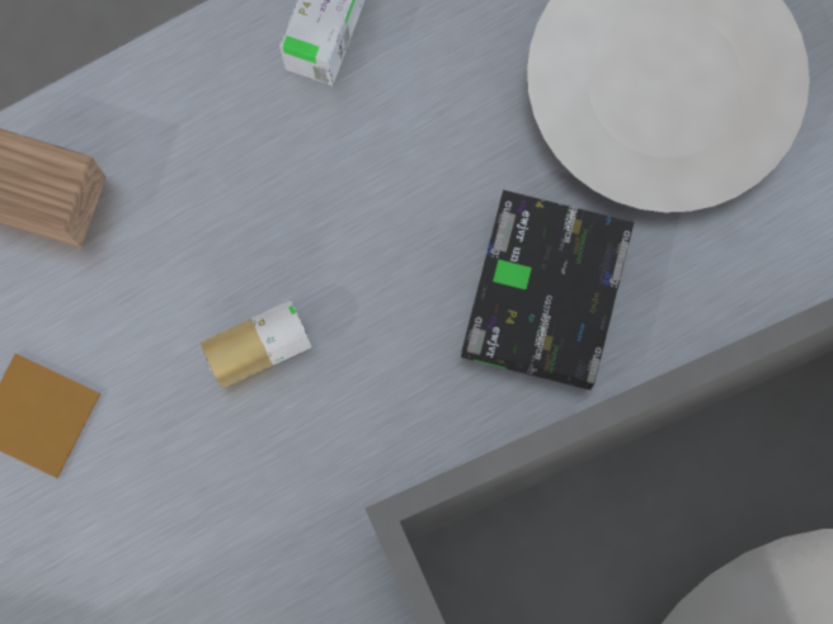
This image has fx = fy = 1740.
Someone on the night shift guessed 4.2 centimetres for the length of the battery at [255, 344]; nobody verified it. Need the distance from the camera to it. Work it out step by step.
Real size ~ 5.0 cm
Endpoints: (209, 366), (301, 323)
Size in pixels = sqrt((301 - 209)**2 + (366 - 323)**2) = 102 px
Depth = focal length * real size / size in pixels = 1740 * 5.0 / 102 = 85.3 cm
